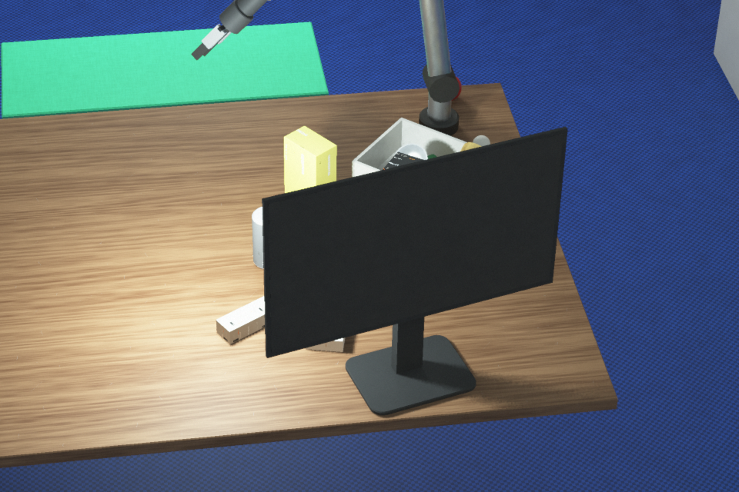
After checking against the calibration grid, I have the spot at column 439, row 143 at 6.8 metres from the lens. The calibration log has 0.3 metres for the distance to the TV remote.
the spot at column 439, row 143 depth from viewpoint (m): 6.8
